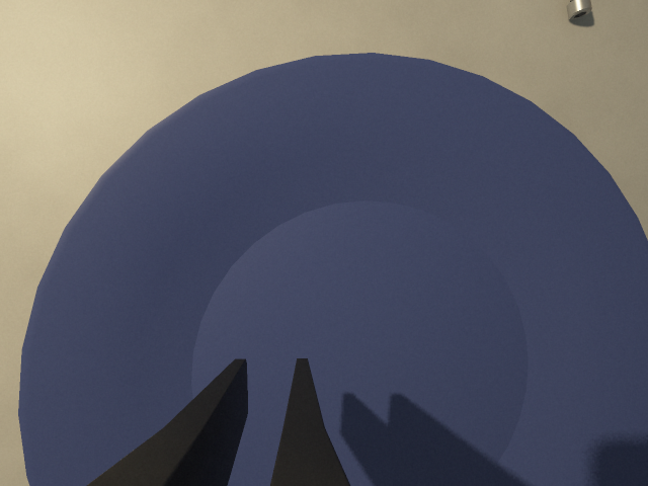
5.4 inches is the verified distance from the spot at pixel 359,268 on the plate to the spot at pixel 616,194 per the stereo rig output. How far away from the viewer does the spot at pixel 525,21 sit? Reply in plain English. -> The spot at pixel 525,21 is at a depth of 8.8 inches.
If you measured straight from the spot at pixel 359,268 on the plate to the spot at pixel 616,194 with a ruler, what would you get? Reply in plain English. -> Measured point to point, the spot at pixel 359,268 on the plate and the spot at pixel 616,194 are 5.4 inches apart.
